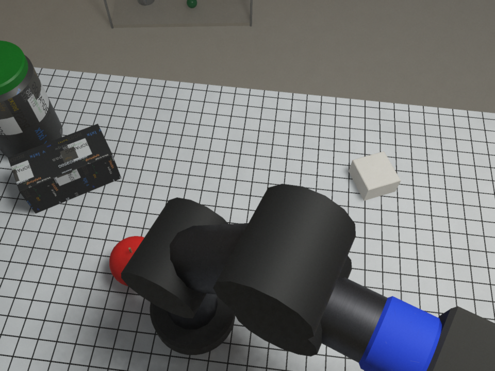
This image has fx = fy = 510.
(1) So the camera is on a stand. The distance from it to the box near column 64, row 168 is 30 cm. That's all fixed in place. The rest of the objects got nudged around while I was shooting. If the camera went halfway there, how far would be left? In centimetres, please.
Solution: 15
